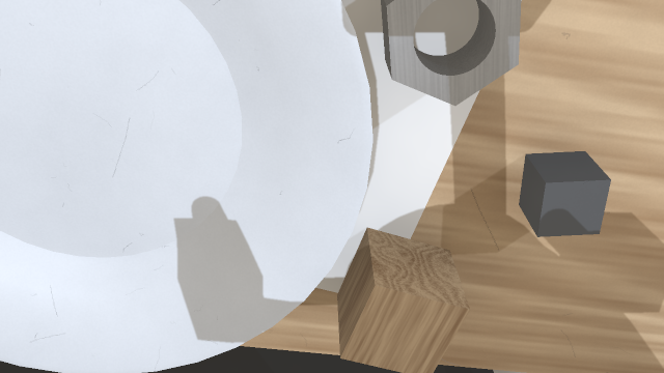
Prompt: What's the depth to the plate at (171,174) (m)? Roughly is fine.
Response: 0.21

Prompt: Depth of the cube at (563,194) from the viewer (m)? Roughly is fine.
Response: 0.2

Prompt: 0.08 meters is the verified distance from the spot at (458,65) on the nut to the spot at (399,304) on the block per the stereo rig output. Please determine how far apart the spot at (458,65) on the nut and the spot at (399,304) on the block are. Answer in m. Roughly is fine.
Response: 0.08

